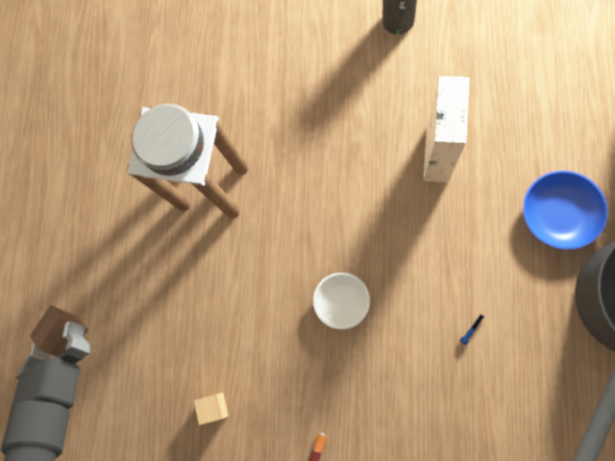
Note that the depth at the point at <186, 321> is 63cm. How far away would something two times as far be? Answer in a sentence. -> That would be 126cm.
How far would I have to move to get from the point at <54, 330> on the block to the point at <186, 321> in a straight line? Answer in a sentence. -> It comes to 13.5cm.
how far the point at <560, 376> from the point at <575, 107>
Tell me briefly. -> 28.9cm
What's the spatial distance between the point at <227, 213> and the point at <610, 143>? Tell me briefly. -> Straight line: 42cm.
